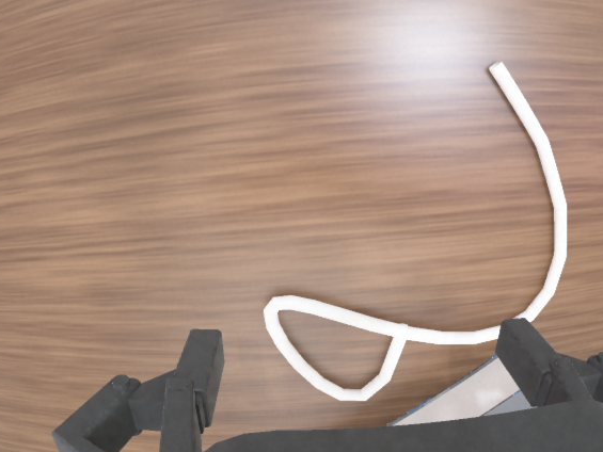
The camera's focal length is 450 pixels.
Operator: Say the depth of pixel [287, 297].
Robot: roughly 7.4 inches
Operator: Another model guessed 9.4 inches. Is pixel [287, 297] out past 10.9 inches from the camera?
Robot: no
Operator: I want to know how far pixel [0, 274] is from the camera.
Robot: roughly 7.6 inches
